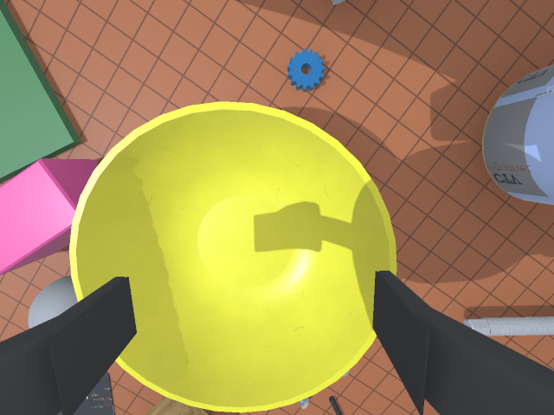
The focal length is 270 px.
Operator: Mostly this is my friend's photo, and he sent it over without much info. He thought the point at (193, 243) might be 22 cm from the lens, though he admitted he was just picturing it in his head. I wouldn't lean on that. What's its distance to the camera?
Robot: 16.2 cm.
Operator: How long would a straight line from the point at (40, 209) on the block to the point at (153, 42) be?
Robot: 10.5 cm.
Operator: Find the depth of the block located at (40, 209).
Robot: 12.6 cm.
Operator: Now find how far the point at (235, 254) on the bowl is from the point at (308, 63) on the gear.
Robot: 11.6 cm.
